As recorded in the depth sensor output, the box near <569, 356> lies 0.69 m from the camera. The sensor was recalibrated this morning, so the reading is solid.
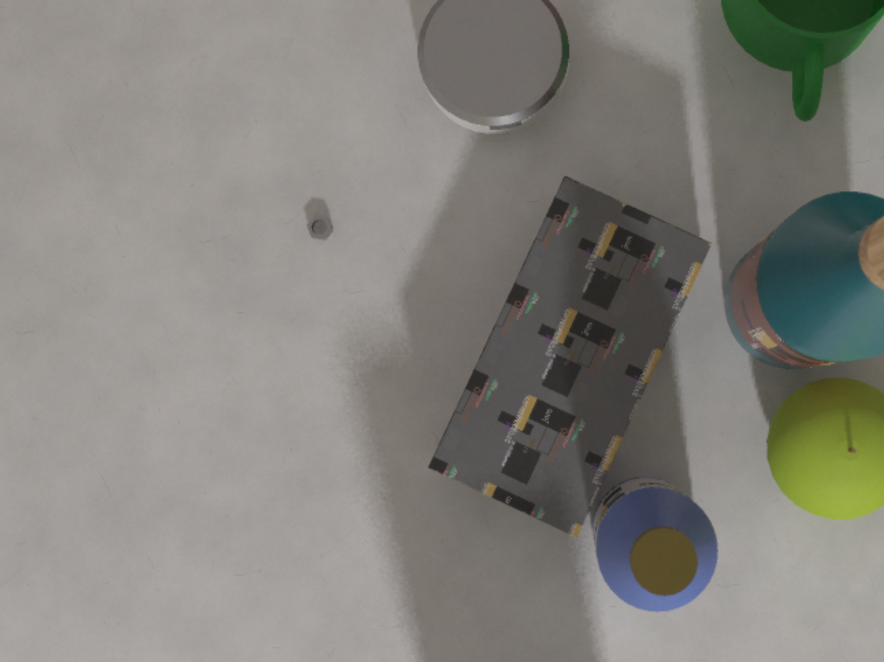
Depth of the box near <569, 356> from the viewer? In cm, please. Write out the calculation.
Distance ~ 69.0 cm (your figure)
There's nothing to calculate: the depth is 69.0 cm.
